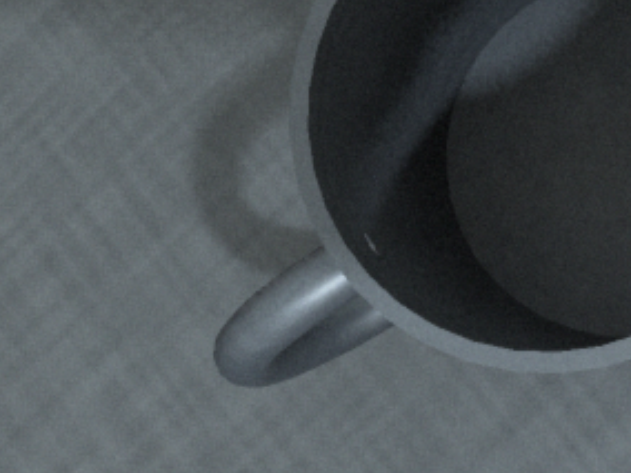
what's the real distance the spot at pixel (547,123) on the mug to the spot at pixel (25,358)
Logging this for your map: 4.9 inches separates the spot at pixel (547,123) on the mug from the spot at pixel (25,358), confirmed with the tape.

4.9 inches

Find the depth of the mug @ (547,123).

12.7 inches

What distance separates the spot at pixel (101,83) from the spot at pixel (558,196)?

4 inches

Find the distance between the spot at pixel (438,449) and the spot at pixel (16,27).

5.1 inches

